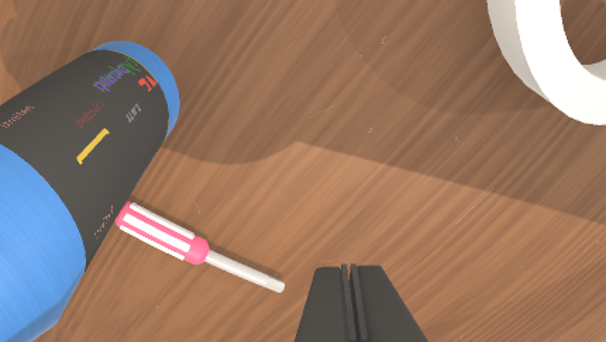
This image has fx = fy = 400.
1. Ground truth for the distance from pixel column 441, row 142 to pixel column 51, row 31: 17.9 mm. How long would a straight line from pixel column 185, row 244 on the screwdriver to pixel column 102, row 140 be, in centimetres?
approx 9.6 cm
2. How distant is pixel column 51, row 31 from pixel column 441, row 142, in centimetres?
That 17.9 mm doesn't fit this picture. I'd estimate 17.9 cm.
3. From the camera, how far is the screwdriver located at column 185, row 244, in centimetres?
I'd estimate 18.2 cm.
